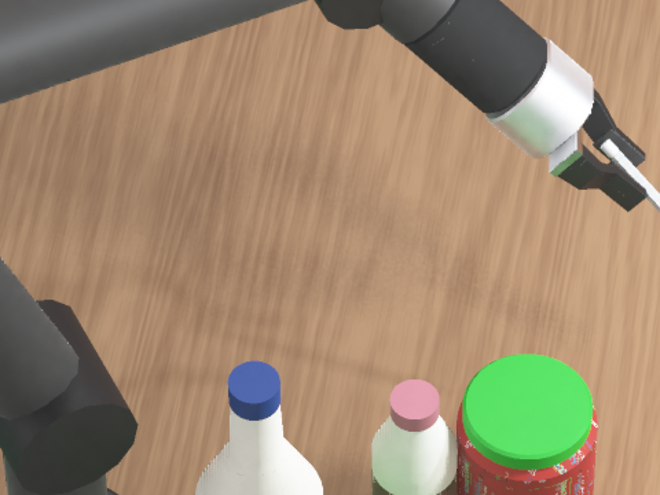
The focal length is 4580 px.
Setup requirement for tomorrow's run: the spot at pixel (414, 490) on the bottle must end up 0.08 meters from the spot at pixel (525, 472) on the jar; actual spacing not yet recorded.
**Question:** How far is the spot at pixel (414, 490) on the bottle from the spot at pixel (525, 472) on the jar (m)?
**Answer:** 0.07

